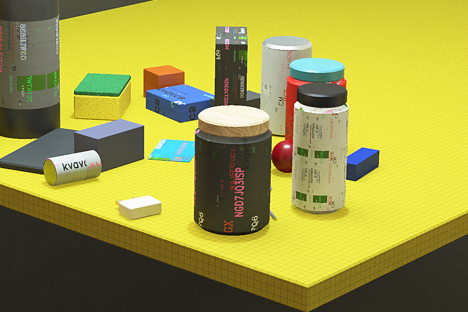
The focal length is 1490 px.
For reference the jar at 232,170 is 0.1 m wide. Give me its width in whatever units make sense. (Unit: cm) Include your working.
Actual size = 10.0 cm (your figure)
So the width is 10.0 cm.
